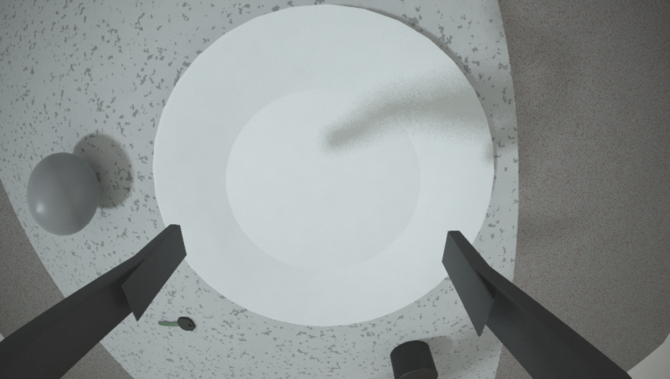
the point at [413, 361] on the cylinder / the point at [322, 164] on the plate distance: 213 millimetres
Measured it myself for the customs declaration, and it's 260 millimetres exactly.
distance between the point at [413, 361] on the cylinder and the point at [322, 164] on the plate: 260 millimetres
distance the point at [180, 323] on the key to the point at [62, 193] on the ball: 218 millimetres
